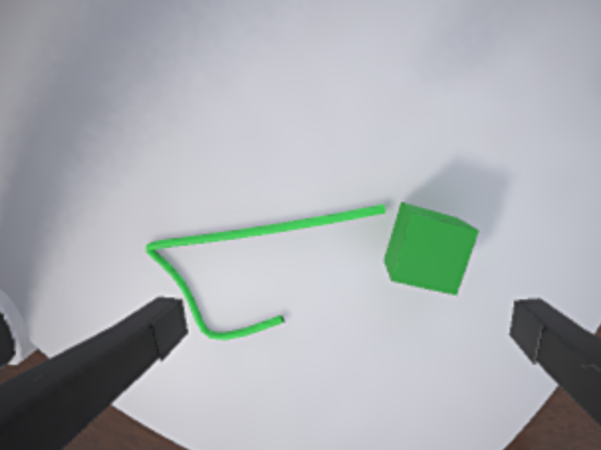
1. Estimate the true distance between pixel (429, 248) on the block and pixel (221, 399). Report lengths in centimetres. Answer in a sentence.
The distance is about 22.7 centimetres.
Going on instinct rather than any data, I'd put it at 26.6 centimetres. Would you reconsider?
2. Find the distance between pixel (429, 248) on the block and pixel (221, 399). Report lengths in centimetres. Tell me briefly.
Close to 22.7 centimetres.
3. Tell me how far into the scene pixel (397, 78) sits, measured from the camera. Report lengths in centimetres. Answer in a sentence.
I'd say 21.7 centimetres.
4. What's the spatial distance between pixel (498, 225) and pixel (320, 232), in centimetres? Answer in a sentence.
It's about 13.1 centimetres.
